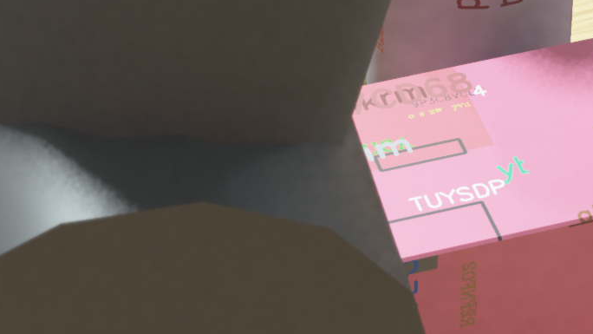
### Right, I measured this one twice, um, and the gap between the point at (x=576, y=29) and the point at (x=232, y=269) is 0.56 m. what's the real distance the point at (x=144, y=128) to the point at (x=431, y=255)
0.307 m

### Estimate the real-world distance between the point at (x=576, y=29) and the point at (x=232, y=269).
0.56 m

